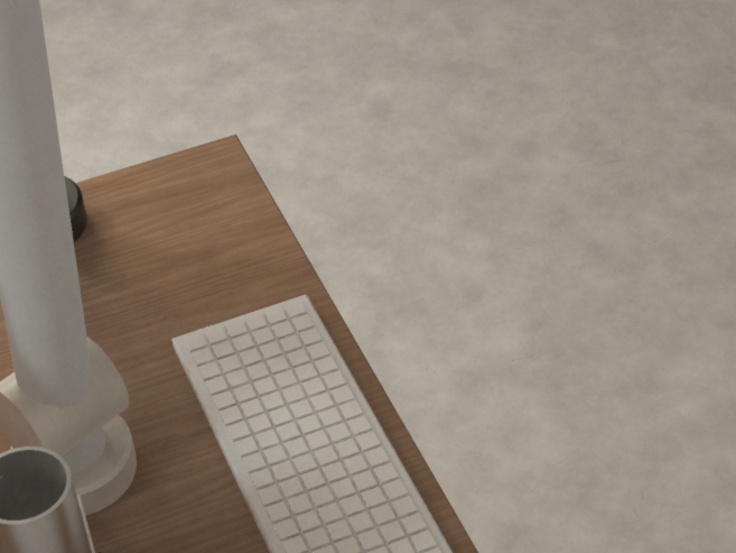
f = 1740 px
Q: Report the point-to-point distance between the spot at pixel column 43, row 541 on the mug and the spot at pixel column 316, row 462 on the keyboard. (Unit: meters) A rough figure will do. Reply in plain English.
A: In the real scene, the spot at pixel column 43, row 541 on the mug and the spot at pixel column 316, row 462 on the keyboard are separated by 0.35 metres, point to point.
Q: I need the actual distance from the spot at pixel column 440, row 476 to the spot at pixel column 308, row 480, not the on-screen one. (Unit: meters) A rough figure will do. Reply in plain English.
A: Measured in 3D, the distance from the spot at pixel column 440, row 476 to the spot at pixel column 308, row 480 is 0.82 metres.
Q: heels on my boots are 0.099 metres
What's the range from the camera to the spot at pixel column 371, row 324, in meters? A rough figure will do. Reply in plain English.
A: The range from the camera to the spot at pixel column 371, row 324 is 2.44 metres.
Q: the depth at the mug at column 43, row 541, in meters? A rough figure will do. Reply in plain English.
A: The distance from the camera to the mug at column 43, row 541 is 1.14 metres.
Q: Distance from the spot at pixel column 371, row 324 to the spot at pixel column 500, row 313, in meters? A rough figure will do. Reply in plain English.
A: Taking depth into account, the spot at pixel column 500, row 313 and the spot at pixel column 371, row 324 are 0.18 metres apart.
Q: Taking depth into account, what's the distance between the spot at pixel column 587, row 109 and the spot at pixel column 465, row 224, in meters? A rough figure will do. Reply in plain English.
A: The spot at pixel column 587, row 109 and the spot at pixel column 465, row 224 are 0.33 metres apart.
